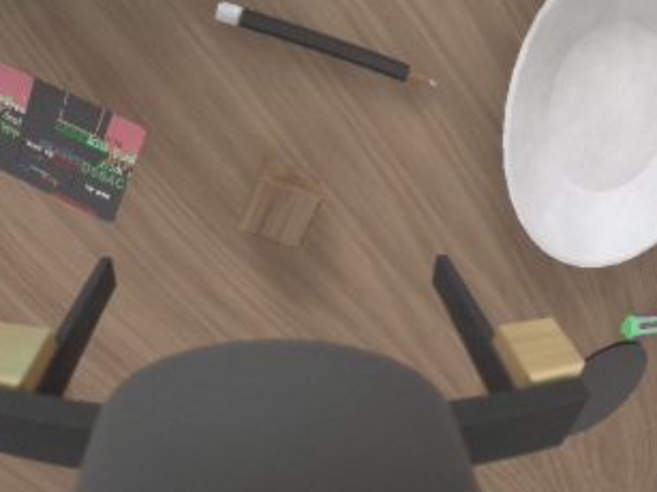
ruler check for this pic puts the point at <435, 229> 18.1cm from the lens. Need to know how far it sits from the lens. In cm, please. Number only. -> 18.1
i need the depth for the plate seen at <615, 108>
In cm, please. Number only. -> 16.1
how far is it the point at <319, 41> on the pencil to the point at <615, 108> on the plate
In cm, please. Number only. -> 12.6
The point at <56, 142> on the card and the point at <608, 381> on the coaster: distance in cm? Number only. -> 32.2
